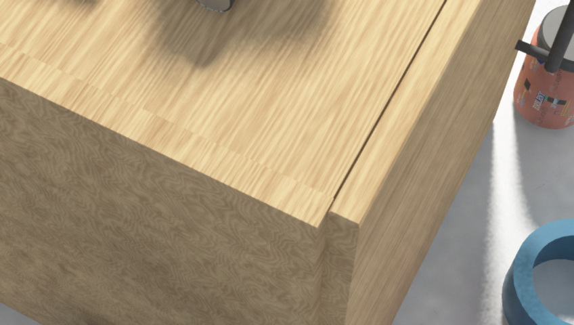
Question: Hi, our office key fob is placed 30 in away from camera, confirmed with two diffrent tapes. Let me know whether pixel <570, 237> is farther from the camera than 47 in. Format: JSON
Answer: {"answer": false}

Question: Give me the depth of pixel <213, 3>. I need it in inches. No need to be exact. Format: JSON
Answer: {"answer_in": 17}

